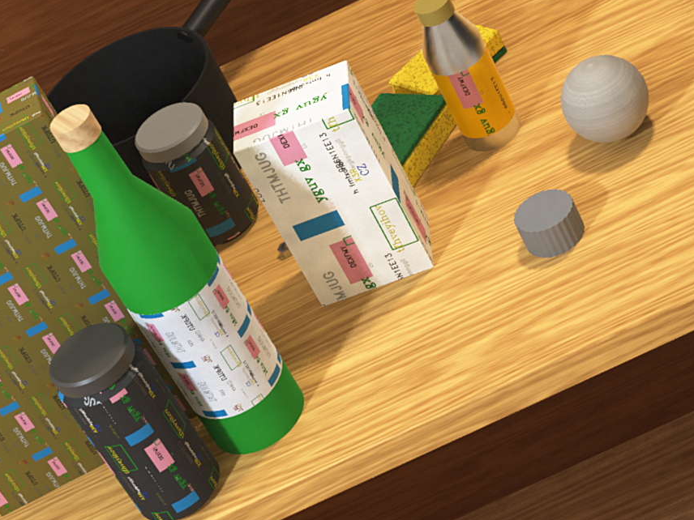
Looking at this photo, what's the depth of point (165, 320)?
around 1.49 metres
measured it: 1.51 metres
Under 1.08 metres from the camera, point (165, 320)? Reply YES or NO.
NO
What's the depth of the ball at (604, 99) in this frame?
around 1.64 metres
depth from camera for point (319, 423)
around 1.59 metres
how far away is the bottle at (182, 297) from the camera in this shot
around 1.5 metres
